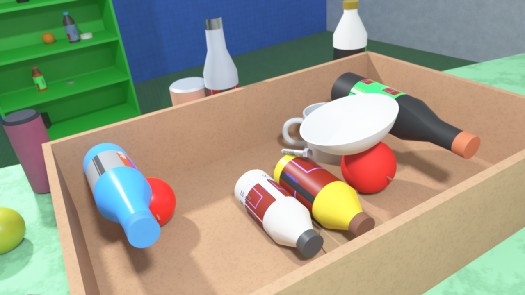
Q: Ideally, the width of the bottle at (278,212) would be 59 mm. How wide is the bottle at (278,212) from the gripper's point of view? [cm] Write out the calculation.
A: Distance from the camera ≈ 49.2 cm
Edge pixels: (264, 229), (295, 198)
Size in the image = √((295 − 264)² + (229 − 198)²) = 44 px
Focal length ≈ 400 px
Physical size = distance from the camera × size in the image ÷ focal length = 49.2 × 44 ÷ 400 = 5.4 cm
